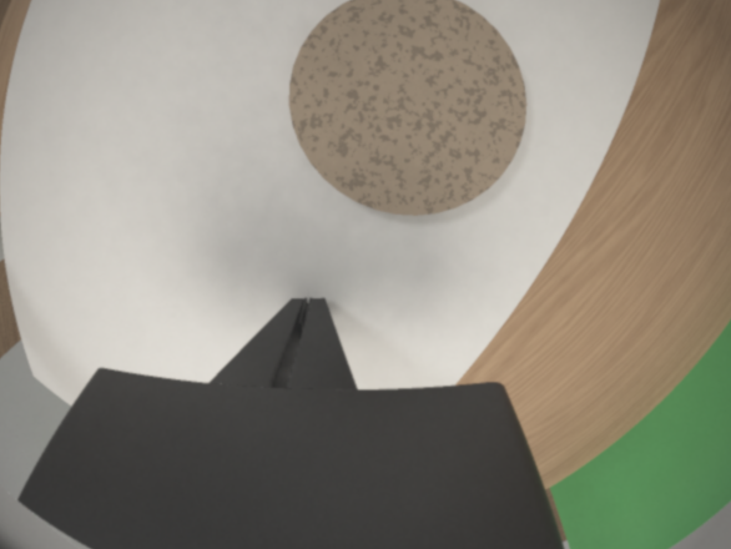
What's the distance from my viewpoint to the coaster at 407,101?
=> 104 millimeters
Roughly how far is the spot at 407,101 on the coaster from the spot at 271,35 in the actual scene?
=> 59 millimeters
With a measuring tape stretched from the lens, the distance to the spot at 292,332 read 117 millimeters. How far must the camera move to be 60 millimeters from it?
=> 57 millimeters
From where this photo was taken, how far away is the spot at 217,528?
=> 41 millimeters
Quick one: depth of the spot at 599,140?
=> 112 millimeters
